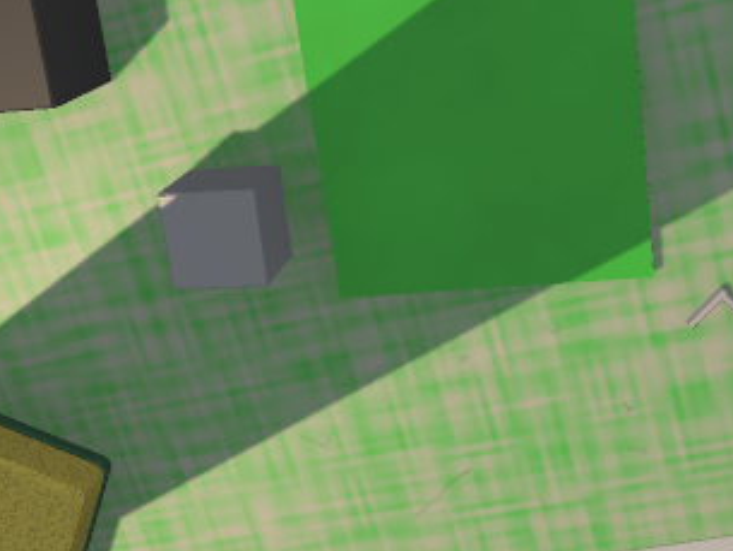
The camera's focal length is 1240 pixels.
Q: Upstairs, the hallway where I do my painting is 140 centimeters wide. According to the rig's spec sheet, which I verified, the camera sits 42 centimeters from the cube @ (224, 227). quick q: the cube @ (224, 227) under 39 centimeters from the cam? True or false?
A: False.
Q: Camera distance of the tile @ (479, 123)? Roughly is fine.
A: About 42 centimeters.
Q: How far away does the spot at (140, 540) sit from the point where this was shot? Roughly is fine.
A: About 51 centimeters.
